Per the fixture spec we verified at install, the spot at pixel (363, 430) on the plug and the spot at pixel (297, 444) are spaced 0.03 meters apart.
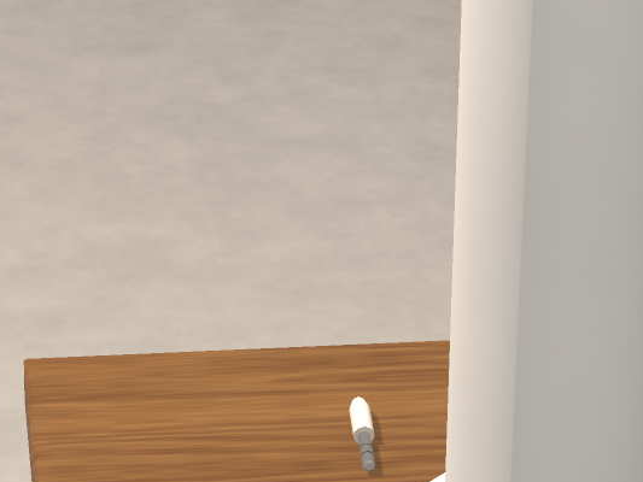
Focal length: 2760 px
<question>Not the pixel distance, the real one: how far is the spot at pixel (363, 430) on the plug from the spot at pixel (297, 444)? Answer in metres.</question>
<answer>0.03 meters</answer>
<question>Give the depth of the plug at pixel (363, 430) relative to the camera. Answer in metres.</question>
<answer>Around 1.22 meters</answer>
